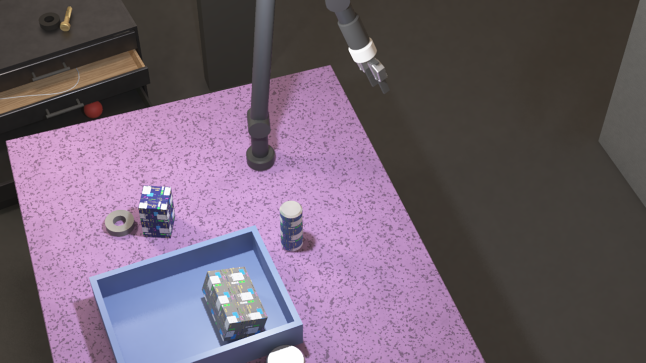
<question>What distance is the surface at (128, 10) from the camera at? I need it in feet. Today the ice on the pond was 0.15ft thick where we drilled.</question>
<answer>13.4ft</answer>
